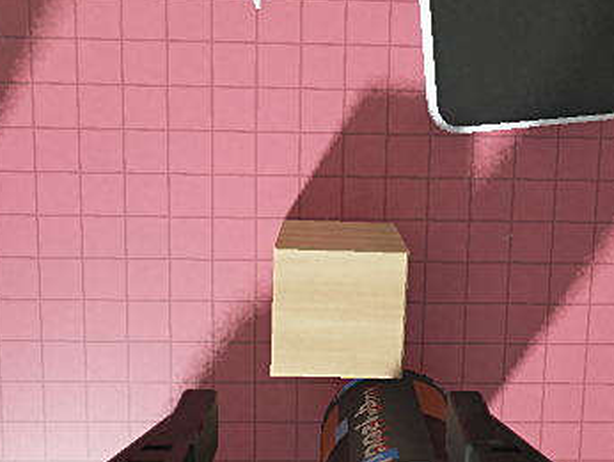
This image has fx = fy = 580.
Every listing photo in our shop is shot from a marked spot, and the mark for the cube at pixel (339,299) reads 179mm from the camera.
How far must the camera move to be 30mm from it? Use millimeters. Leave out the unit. 149
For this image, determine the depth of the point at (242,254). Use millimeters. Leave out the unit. 219
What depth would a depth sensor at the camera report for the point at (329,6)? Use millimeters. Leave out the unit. 198
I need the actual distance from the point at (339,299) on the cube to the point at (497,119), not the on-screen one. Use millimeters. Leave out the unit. 83
